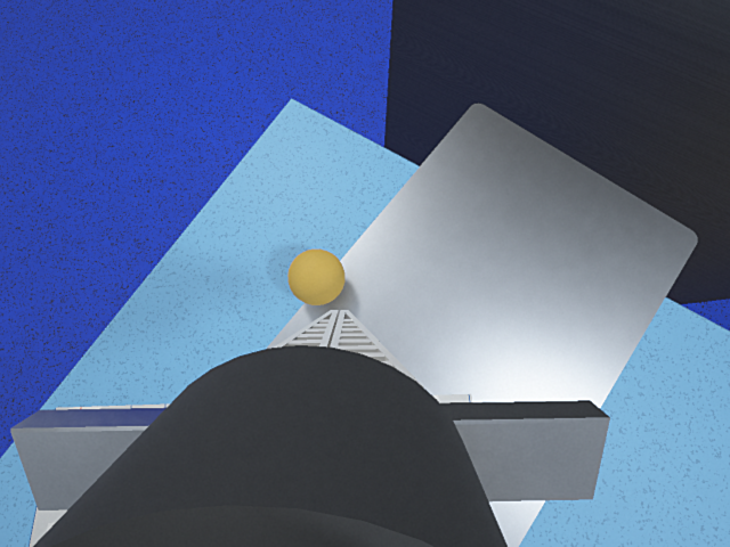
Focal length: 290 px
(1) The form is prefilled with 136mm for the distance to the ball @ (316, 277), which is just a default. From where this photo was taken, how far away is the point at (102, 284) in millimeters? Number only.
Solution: 1192
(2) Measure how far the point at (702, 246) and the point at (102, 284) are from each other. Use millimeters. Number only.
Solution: 1735
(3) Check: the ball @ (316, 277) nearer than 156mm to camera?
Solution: no
